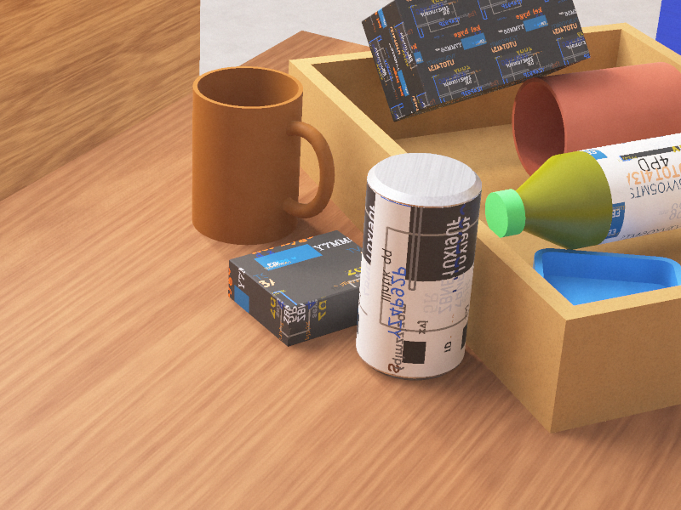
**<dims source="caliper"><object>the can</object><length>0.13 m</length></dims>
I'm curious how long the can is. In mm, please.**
130mm

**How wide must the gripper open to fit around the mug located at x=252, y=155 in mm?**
approximately 95mm

